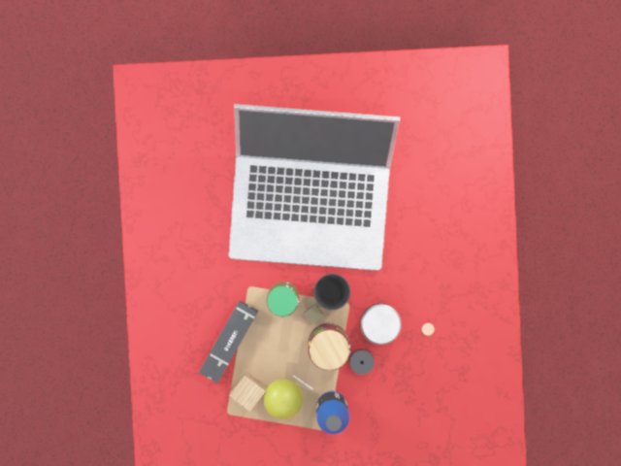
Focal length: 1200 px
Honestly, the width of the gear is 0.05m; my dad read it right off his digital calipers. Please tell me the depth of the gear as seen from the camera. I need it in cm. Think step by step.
Real size: about 5.0 cm (as stated)
Endpoints: (349, 361), (374, 361)
Size in pixels = 374 - 349 = 25 px
Distance from the camera = focal length * real size / size in pixels = 1200 * 5.0 / 25 = 240.0 cm
